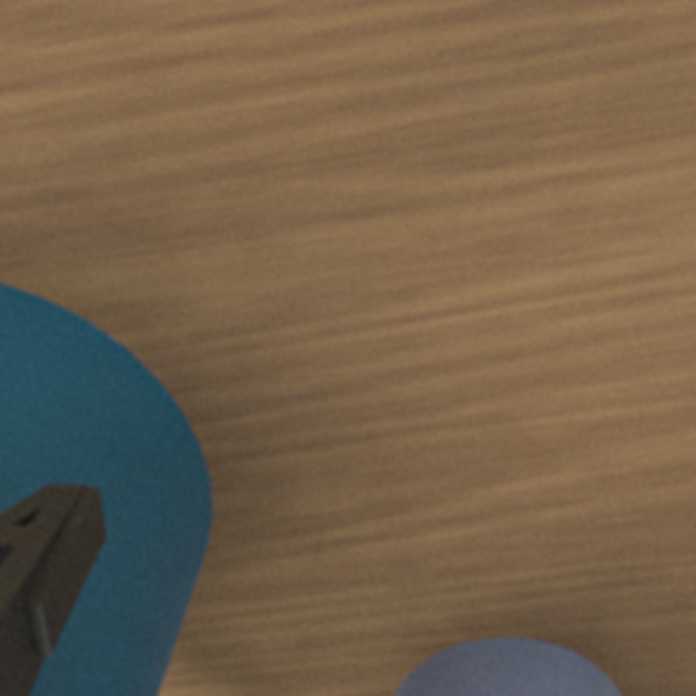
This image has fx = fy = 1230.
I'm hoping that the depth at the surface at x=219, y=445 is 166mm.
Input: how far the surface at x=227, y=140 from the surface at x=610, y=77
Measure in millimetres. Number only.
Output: 62
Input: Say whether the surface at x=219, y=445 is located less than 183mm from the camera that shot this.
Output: Nope.
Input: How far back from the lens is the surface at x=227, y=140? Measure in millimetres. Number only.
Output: 199
